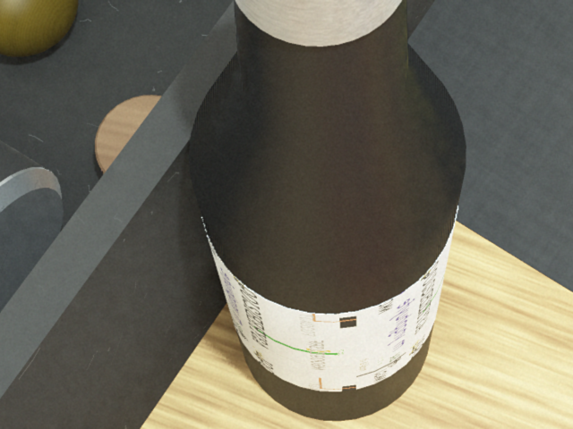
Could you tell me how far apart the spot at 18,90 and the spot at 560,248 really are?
7.3 inches.

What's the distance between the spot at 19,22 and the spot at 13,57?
1.3 inches.

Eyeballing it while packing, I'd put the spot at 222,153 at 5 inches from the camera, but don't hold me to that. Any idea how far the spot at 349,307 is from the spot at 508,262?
5.4 inches.

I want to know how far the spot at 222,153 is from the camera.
10.5 inches.

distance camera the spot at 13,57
17.8 inches.

